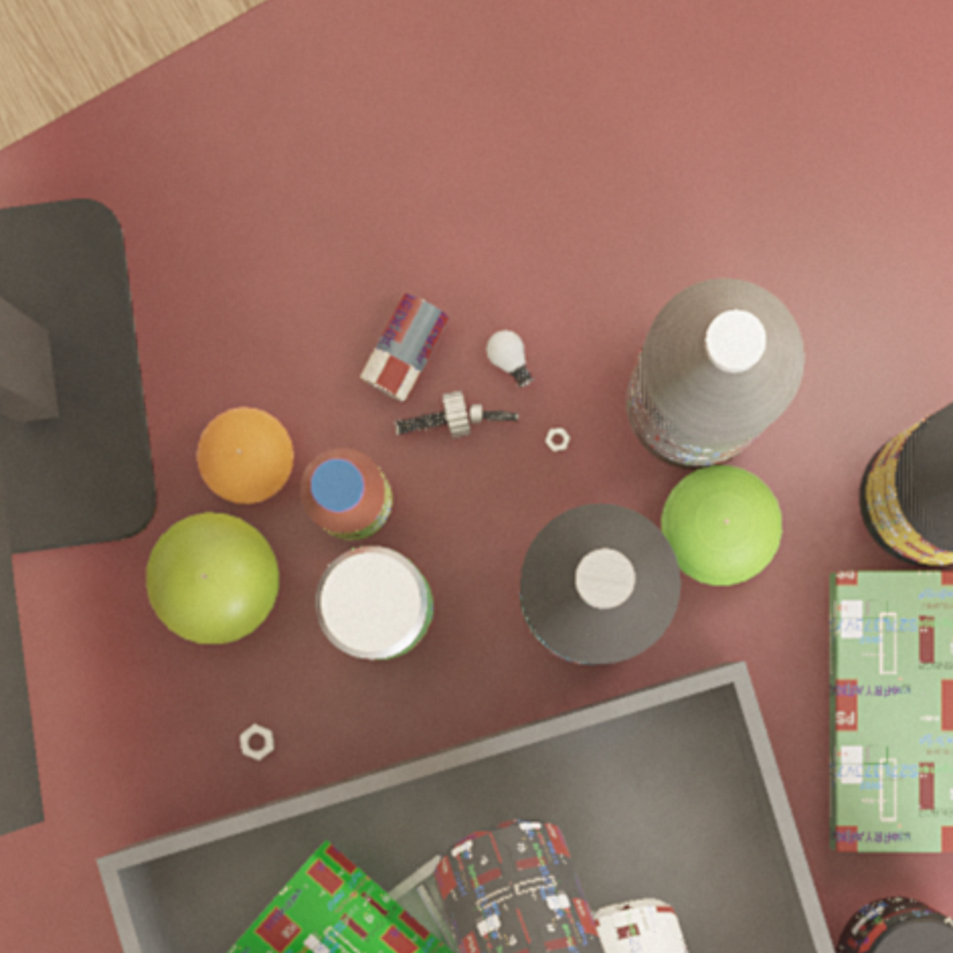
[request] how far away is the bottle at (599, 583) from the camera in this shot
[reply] Approximately 1.34 m.
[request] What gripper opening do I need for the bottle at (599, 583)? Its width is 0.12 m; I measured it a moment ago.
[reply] 0.12 m wide.
